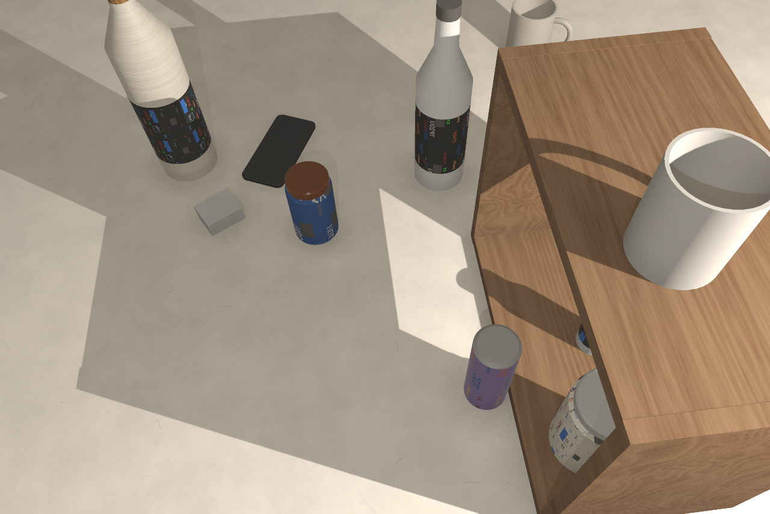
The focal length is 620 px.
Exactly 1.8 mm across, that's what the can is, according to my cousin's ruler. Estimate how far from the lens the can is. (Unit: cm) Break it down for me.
1.8 mm can't be right, so I'll go by the picture.
Physical span ≈ 4.9 cm
Edges: (469, 359), (513, 374)
Apparent span = √((513 − 469)² + (374 − 359)²) = 46 px
Distance = focal length × physical span ÷ apparent span = 620 × 4.9 ÷ 46 = 66.0 cm
